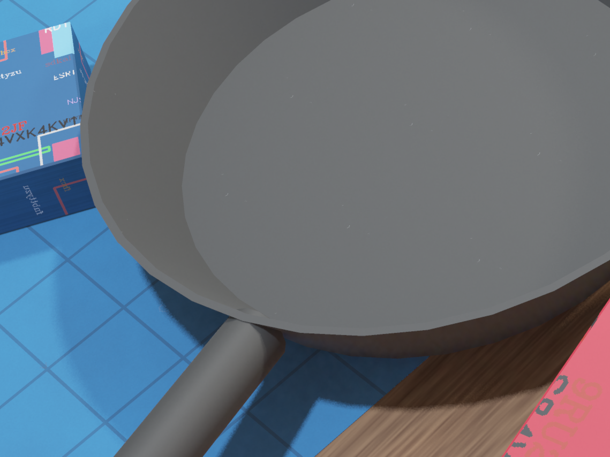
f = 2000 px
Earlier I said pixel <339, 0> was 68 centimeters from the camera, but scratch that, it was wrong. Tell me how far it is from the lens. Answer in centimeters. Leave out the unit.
80.1
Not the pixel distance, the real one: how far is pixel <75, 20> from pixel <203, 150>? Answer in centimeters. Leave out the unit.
10.9
